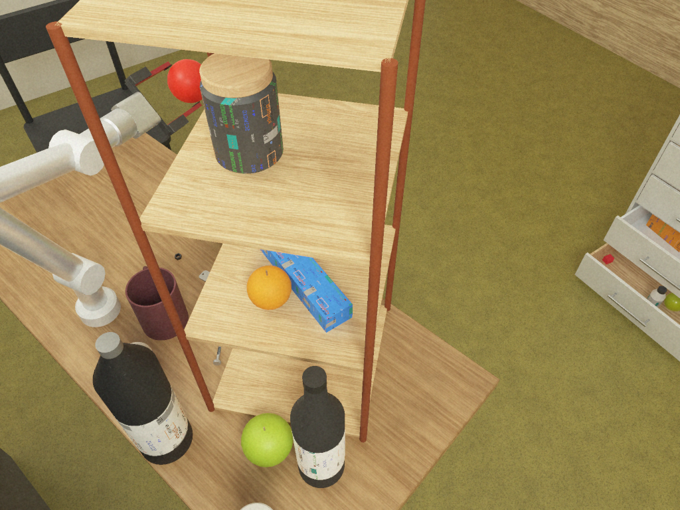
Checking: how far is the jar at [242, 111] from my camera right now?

60.5cm

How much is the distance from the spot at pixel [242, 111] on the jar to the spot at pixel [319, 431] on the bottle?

41.9cm

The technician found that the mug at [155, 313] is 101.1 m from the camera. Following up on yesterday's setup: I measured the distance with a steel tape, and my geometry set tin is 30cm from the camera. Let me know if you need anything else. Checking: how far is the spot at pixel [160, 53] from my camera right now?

327.7cm

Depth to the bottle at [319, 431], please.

75.1cm

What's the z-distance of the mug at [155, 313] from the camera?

101.1 m can't be right. It looks like about 101.1cm.

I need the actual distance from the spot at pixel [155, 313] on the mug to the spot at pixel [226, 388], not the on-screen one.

18.3cm

